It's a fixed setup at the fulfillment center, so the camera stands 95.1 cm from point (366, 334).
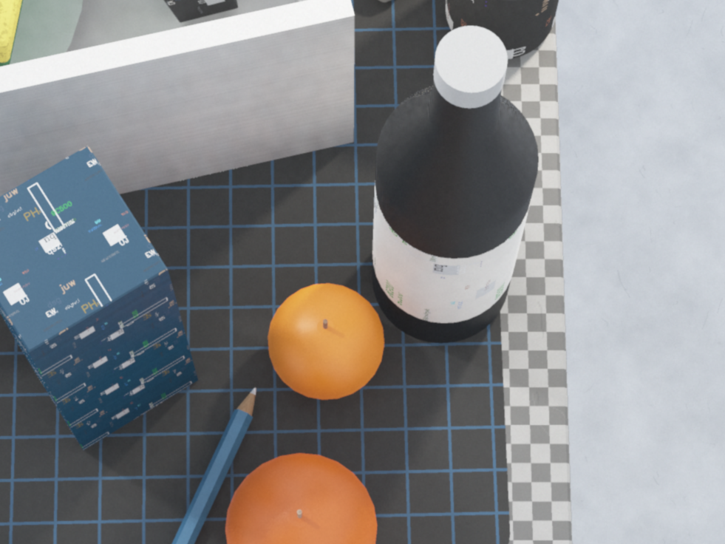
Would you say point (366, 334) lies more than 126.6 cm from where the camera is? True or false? false
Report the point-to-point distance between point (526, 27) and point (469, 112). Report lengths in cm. roughly 24.3 cm
